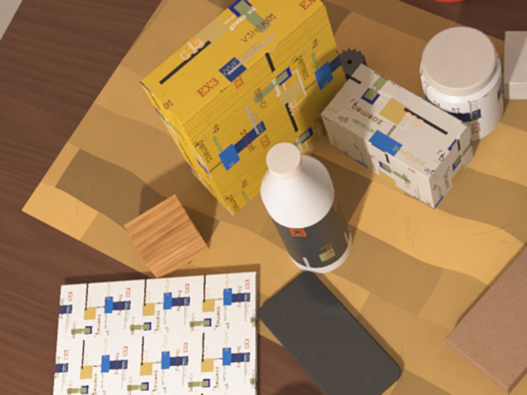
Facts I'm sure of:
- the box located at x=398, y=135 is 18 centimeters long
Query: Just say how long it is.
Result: 18 centimeters
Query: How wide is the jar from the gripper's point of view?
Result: 9.1 centimeters
